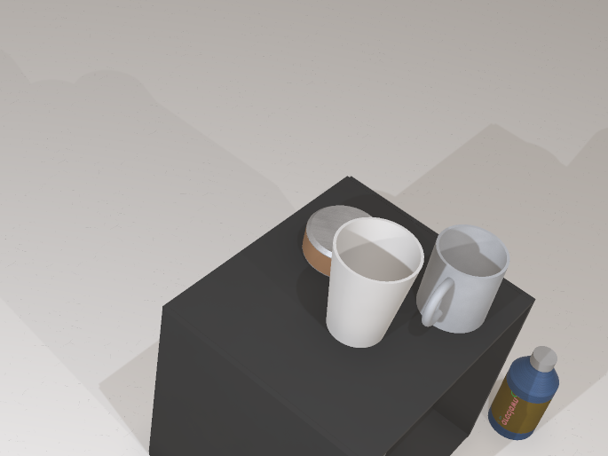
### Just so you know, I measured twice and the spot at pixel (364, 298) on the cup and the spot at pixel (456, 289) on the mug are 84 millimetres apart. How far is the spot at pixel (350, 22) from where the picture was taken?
The camera sees the spot at pixel (350, 22) at a depth of 1454 millimetres.

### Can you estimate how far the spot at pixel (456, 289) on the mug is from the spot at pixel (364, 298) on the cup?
The vector from the spot at pixel (364, 298) on the cup to the spot at pixel (456, 289) on the mug has a length of 84 millimetres.

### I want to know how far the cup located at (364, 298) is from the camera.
The cup located at (364, 298) sits 720 millimetres from the camera.

